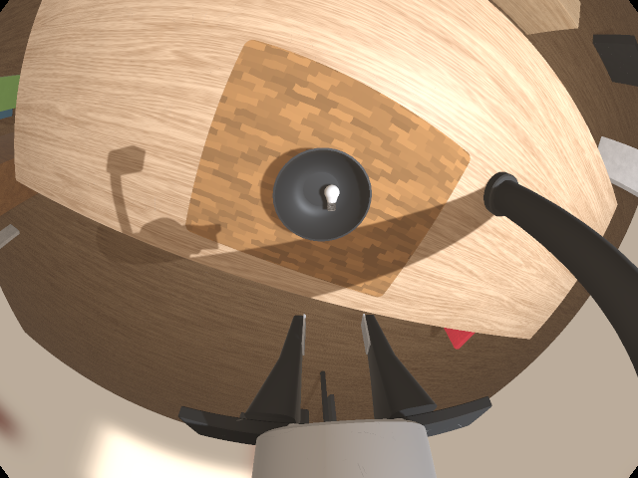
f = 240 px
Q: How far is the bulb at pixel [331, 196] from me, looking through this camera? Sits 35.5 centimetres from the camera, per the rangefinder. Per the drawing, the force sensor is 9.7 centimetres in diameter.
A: 35.5 centimetres.
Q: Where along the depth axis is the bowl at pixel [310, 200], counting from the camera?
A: Approximately 38 centimetres.
